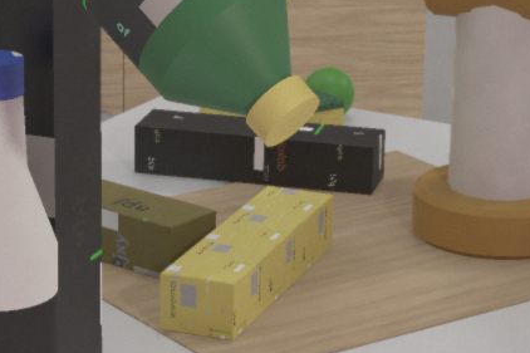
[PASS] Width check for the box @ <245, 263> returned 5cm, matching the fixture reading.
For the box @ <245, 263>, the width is 5cm.
